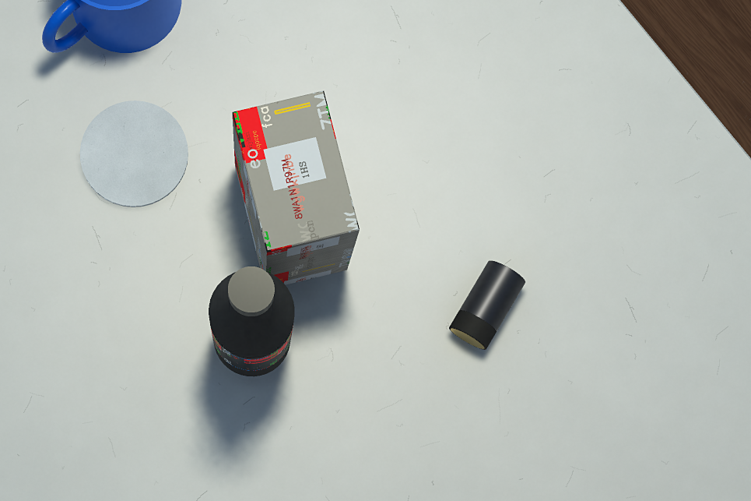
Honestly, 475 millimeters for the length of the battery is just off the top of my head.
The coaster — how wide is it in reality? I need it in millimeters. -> roughly 85 millimeters
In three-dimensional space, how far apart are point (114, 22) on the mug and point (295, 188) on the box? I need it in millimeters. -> The distance is about 216 millimeters.
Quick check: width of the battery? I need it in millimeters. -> Roughly 32 millimeters.
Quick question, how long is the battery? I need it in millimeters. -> Probably 65 millimeters.
